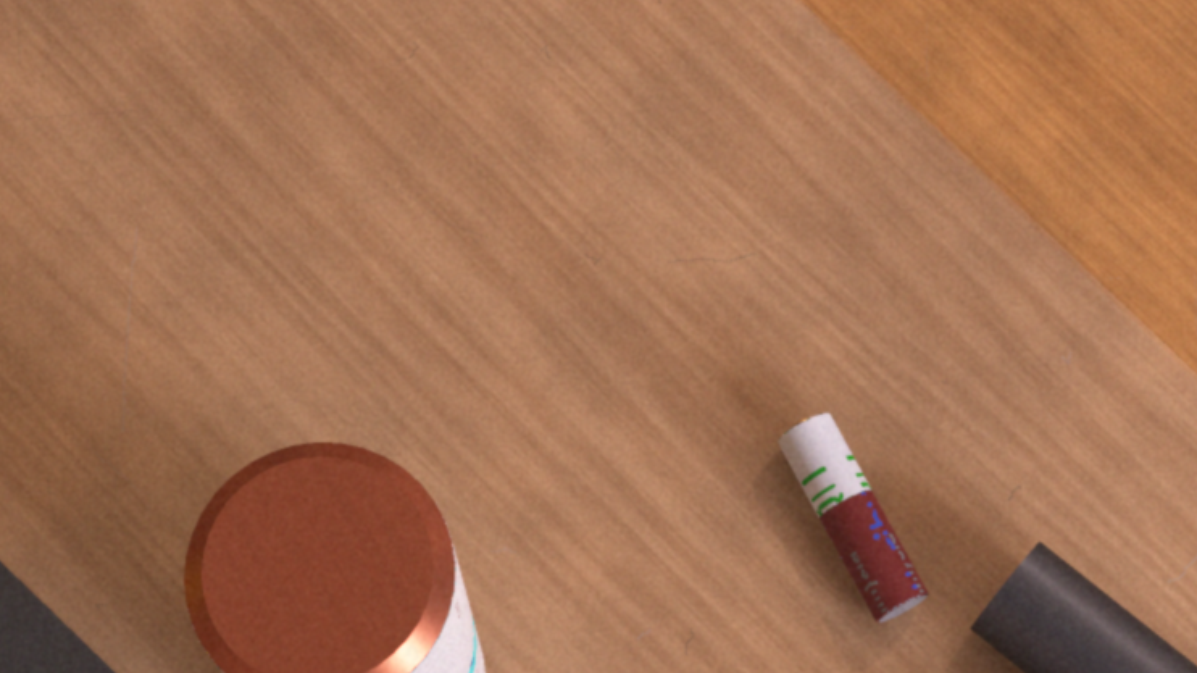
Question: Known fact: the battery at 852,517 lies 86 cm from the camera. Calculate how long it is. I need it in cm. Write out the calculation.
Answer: Distance from the camera = 86.0 cm (as stated)
Edges: (800, 422), (903, 610)
Size in the image = sqrt((903 - 800)^2 + (610 - 422)^2) = 214 px
Focal length ≈ 2950 px
Physical size = distance from the camera * size in the image / focal length = 86.0 * 214 / 2950 = 6.2 cm
